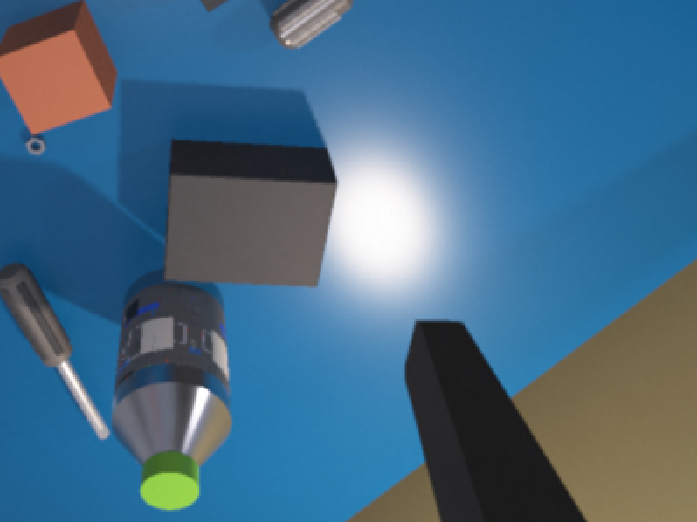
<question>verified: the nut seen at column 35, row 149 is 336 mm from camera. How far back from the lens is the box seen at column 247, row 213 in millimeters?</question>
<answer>Around 343 mm</answer>
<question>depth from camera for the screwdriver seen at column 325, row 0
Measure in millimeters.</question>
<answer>Around 305 mm</answer>
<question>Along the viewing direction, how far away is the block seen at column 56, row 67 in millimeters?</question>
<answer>Around 281 mm</answer>
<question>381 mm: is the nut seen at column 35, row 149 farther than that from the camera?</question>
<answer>No</answer>
